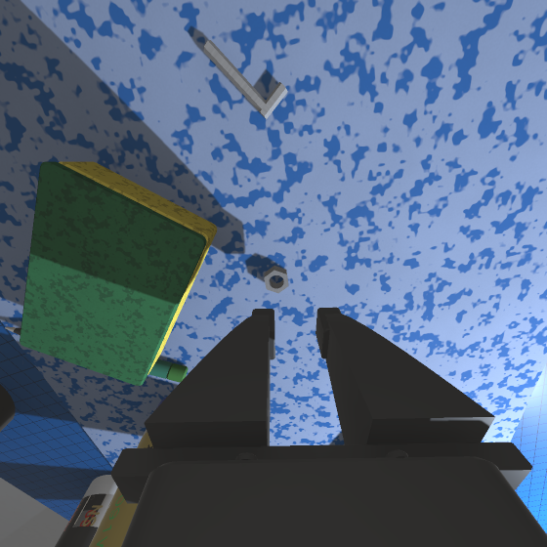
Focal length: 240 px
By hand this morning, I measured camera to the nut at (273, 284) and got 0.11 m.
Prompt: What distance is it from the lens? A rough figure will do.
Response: 0.11 m

